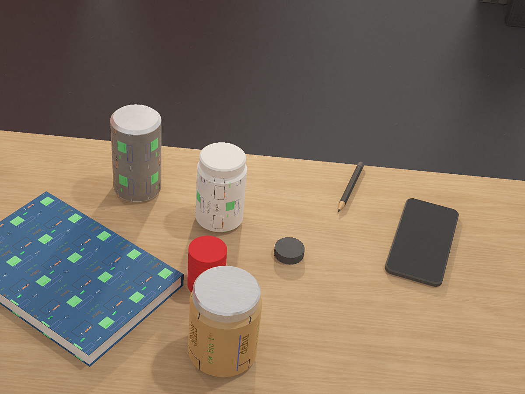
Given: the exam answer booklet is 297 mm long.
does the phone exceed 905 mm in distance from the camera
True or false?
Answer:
True
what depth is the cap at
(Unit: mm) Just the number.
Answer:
1106
